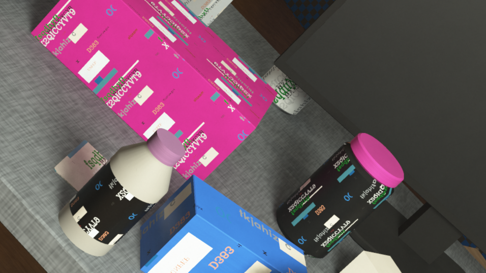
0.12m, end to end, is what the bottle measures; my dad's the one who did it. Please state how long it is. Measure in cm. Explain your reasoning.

Actual size = 12.0 cm (as stated)
So the length is 12.0 cm.
